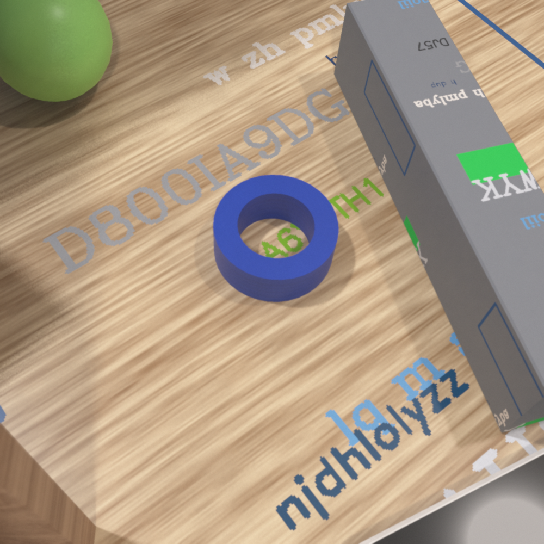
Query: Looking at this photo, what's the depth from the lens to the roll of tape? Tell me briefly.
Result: The roll of tape sits 30.1 cm from the camera.
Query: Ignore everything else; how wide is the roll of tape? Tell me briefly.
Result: Width-wise, the roll of tape comes in at 5.1 cm.
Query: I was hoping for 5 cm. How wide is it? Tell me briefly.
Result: Edge to edge, the roll of tape spans 5.1 cm.
